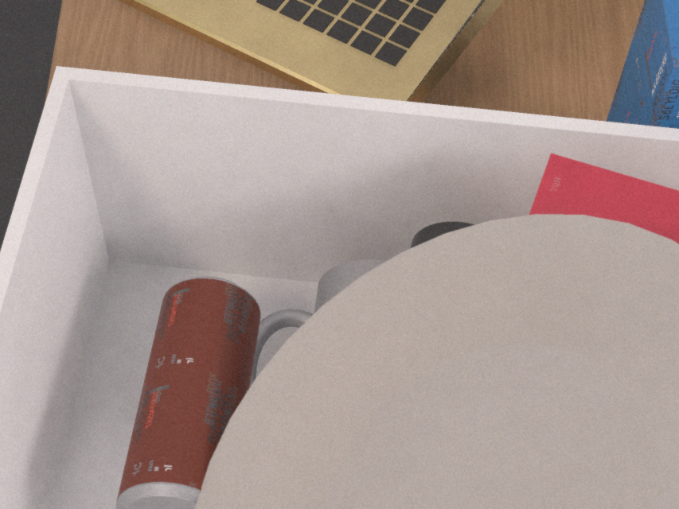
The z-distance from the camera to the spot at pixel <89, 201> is 28.1 in.
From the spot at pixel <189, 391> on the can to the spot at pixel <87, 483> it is 4.8 in.
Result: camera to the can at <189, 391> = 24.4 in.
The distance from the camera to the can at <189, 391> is 24.4 in.
